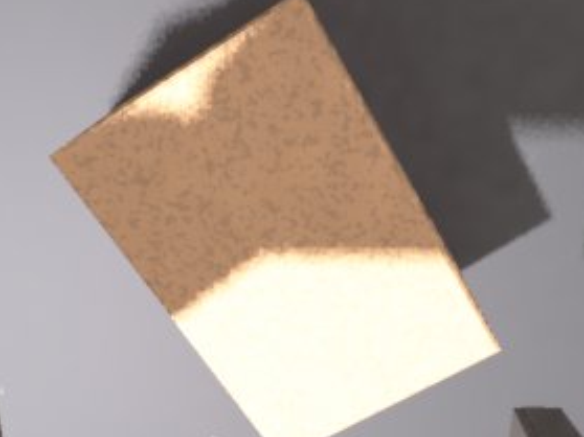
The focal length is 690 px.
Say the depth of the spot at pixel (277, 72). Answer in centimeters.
12.2 cm
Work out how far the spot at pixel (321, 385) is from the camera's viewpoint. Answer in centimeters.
14.3 cm
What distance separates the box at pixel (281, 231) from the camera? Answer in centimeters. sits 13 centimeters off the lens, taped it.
13 cm
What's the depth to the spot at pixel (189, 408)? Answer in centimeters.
19.1 cm
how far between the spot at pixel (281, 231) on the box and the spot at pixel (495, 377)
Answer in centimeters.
9 cm
